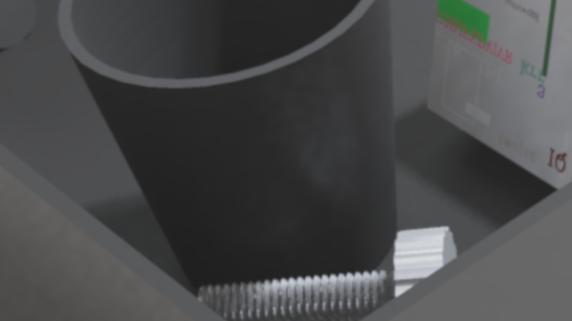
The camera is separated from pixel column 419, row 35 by 70 centimeters.
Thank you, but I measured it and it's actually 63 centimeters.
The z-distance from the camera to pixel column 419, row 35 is 63 centimeters.
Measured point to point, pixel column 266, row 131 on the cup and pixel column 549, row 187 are 8 centimeters apart.
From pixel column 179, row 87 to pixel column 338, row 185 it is 5 centimeters.
